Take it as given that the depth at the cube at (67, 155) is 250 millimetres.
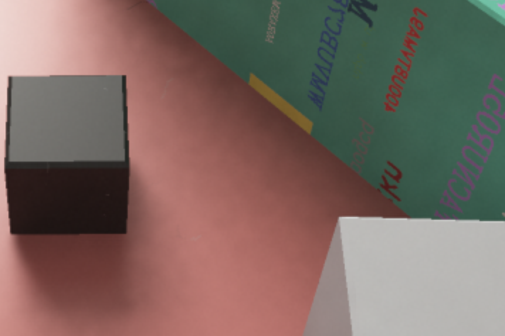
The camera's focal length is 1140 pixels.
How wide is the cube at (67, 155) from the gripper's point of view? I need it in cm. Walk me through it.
Depth ≈ 25.0 cm (from the question)
Edges: (4, 155), (128, 155)
Apparent size = 128 − 4 = 124 px
Physical size = depth × apparent size ÷ focal length = 25.0 × 124 ÷ 1140 = 2.7 cm
